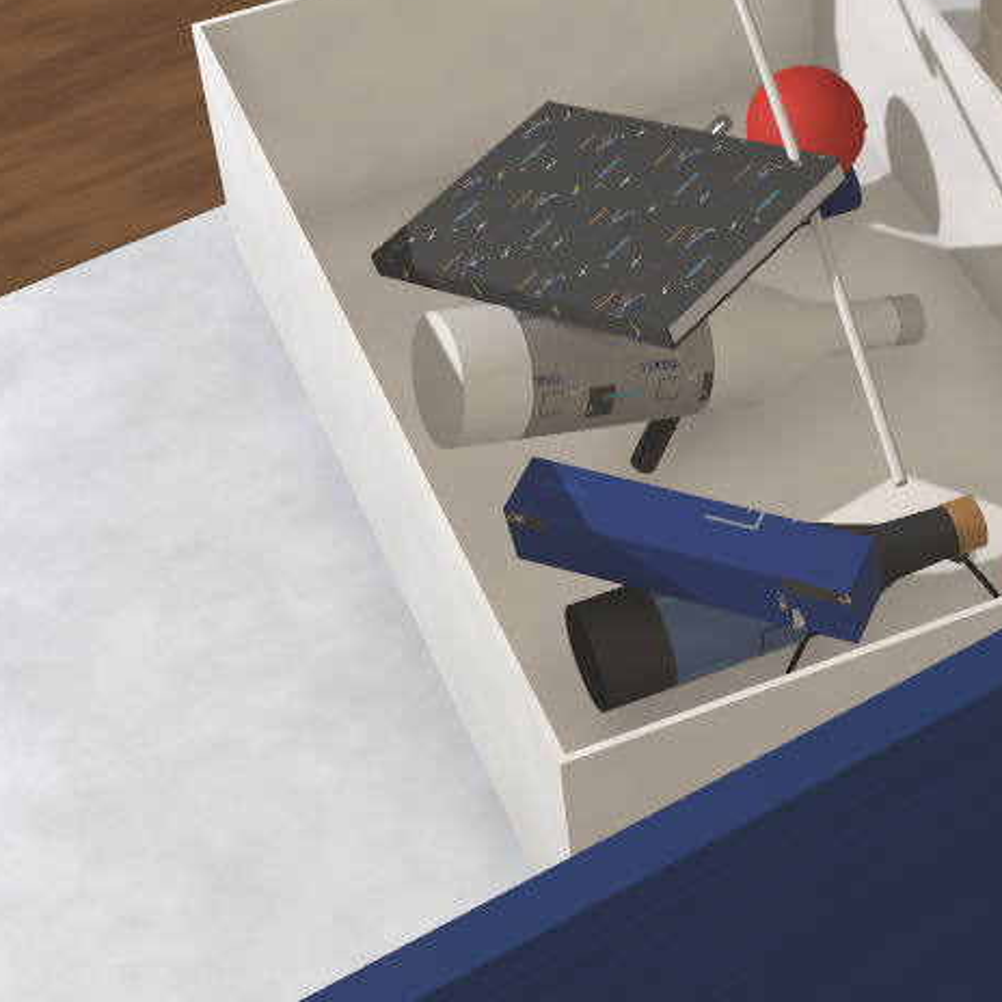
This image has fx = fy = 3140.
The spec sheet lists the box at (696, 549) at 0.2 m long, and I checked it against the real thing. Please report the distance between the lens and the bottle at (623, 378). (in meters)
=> approx. 1.7 m
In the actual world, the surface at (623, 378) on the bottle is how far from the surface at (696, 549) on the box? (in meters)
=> approx. 0.14 m
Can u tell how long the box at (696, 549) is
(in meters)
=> 0.2 m
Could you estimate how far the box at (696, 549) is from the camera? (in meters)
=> approx. 1.59 m
